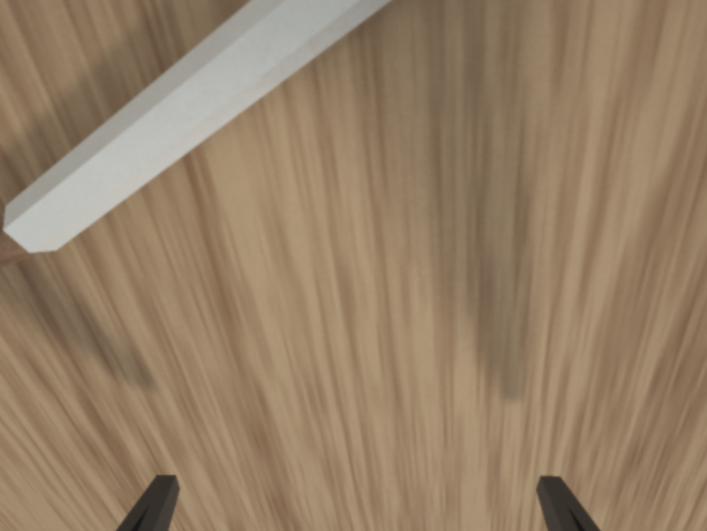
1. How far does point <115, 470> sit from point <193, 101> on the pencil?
3.9in
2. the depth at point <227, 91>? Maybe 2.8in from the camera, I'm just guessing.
2.5in
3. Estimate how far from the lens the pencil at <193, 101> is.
2.6in
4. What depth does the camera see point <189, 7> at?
2.7in
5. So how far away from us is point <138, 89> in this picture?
2.9in
